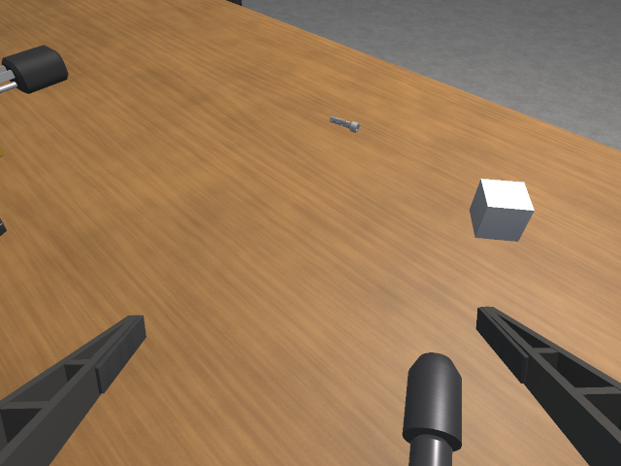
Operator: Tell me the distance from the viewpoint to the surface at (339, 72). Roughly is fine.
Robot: Roughly 39 cm.
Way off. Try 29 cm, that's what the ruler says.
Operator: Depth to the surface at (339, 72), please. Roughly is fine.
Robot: 29 cm, as you mentioned.
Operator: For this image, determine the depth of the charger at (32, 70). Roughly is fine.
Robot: That's 26 cm.
